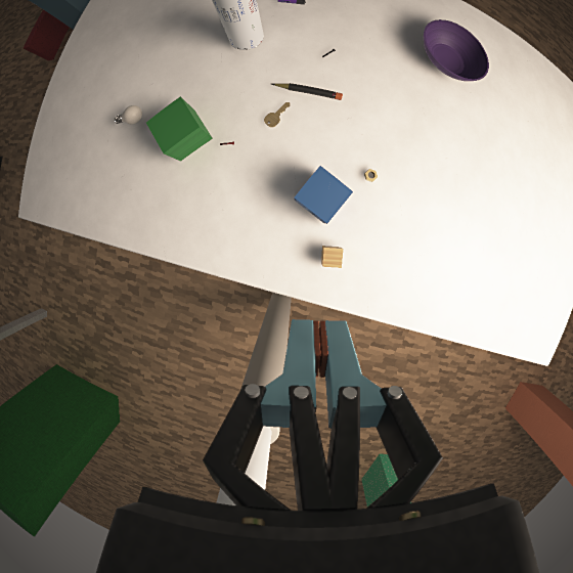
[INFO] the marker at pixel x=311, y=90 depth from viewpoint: 13 in
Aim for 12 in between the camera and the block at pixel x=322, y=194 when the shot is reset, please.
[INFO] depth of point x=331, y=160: 14 in
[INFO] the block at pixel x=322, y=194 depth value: 13 in
